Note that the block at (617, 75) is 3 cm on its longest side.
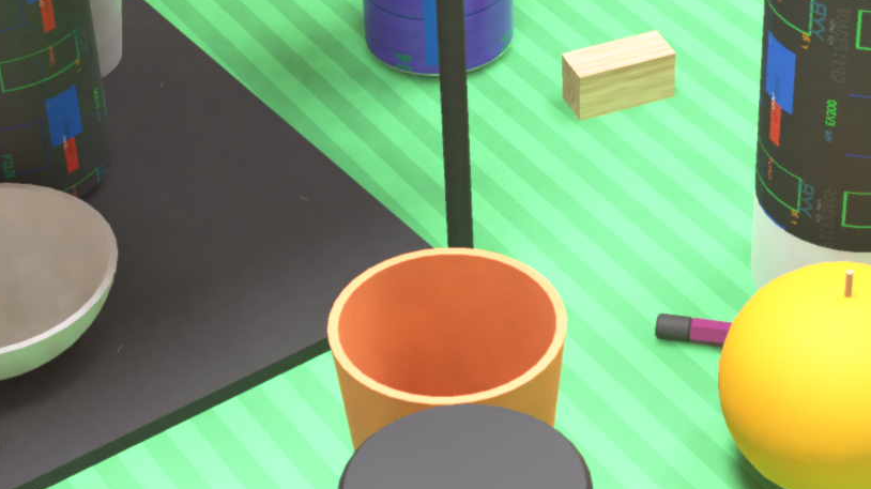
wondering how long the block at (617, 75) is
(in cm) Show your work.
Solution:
Real size ≈ 3.0 cm (given)
No estimate is needed, so the answer is 3.0 cm.
